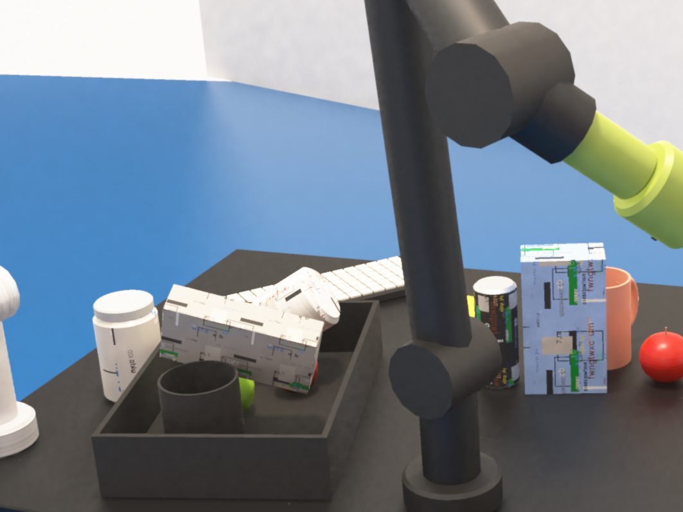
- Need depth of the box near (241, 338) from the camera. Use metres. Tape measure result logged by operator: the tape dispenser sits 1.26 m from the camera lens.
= 1.51
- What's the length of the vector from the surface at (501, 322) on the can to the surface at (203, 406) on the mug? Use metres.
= 0.38
